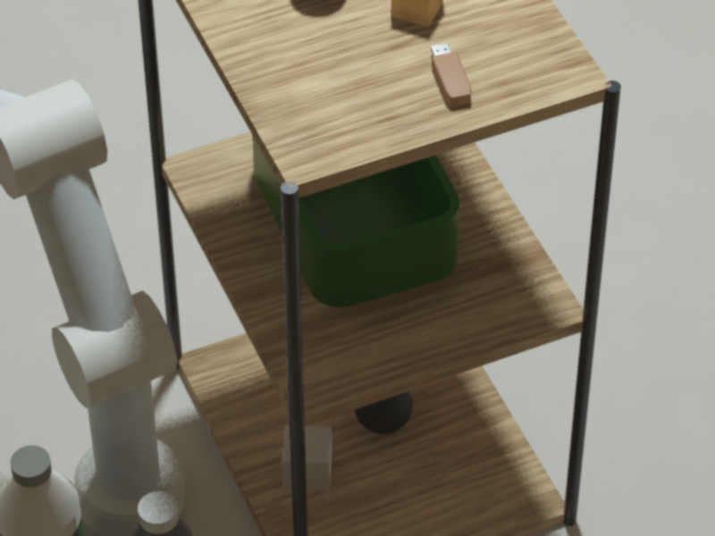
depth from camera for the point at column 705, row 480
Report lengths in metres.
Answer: ~2.14 meters
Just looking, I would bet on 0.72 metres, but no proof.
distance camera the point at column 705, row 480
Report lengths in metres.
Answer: ~2.14 meters
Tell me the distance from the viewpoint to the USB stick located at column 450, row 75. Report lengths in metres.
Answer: ~1.73 meters
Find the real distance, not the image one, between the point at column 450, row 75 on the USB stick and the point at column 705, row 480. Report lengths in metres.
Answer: ~0.55 meters
